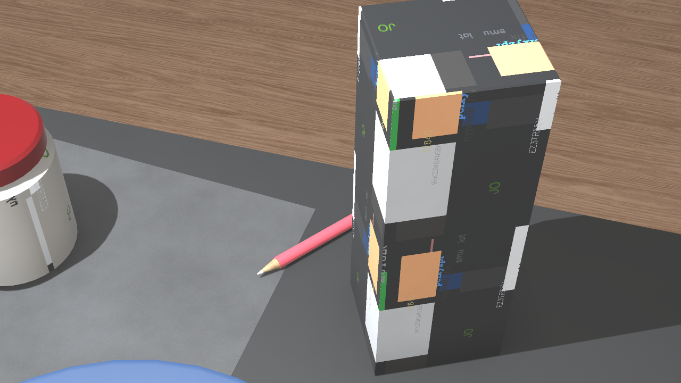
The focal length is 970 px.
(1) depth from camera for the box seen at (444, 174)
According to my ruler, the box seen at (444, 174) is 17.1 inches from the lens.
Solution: 17.1 inches
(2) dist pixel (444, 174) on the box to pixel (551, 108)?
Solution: 2.2 inches
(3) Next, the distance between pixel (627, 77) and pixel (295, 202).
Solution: 53.8 inches
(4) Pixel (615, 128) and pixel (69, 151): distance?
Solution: 50.6 inches
